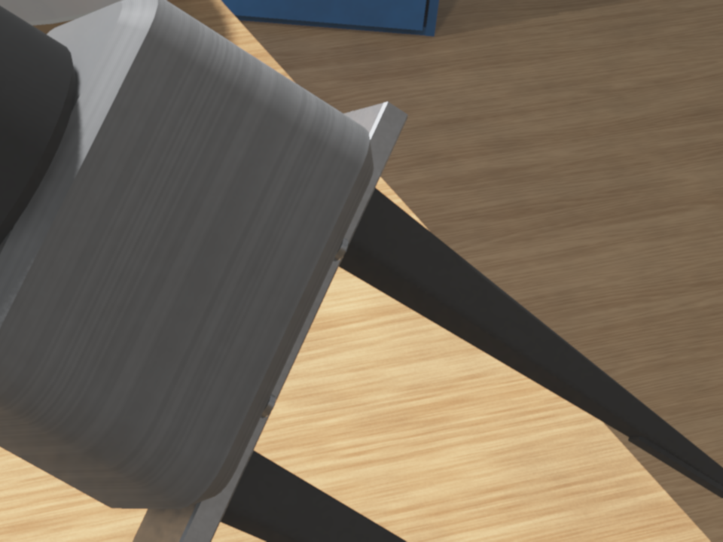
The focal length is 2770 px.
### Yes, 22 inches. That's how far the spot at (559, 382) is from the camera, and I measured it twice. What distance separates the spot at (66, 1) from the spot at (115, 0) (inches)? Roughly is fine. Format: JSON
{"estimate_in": 1}

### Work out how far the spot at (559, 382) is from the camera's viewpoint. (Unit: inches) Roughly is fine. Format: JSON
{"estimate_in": 22}

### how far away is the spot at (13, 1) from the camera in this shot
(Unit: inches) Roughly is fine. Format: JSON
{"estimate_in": 41}

